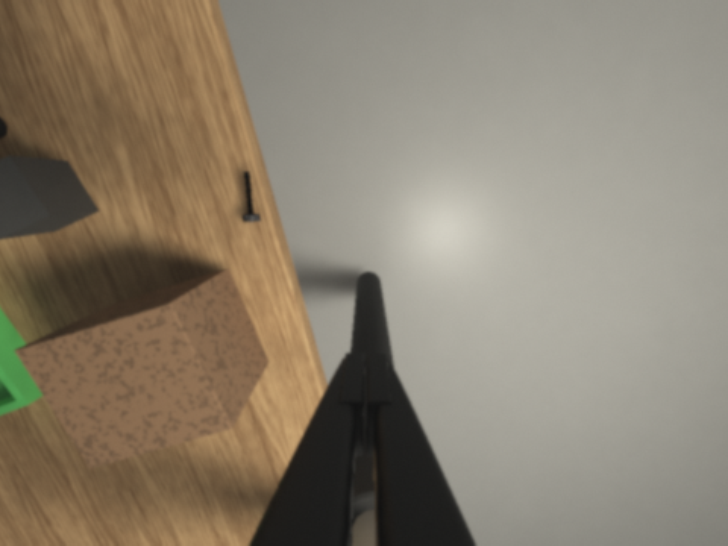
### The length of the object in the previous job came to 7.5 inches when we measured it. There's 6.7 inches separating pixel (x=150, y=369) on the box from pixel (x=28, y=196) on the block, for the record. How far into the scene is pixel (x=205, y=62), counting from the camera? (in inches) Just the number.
11.4

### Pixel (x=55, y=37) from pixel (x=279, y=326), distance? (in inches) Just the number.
12.3

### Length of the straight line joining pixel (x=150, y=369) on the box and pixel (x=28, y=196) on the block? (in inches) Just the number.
6.7

